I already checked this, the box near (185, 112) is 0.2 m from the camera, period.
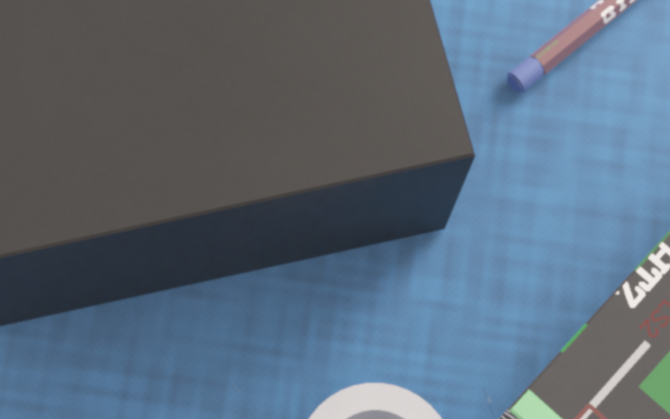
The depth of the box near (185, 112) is 0.2 m.
